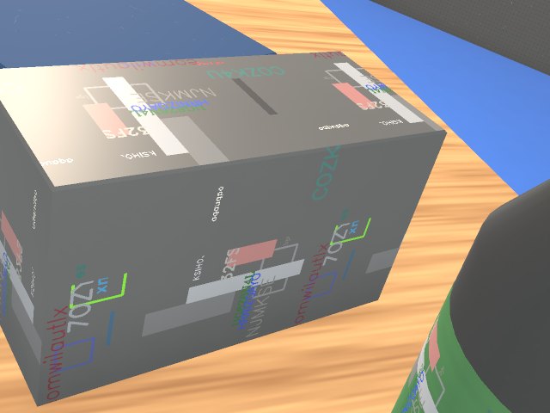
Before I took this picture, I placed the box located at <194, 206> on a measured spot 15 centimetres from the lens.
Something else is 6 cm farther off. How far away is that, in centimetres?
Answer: 21 cm
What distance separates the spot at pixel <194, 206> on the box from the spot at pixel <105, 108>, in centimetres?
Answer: 2.9 cm
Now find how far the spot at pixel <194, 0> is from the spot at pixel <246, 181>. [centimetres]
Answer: 25.5 cm
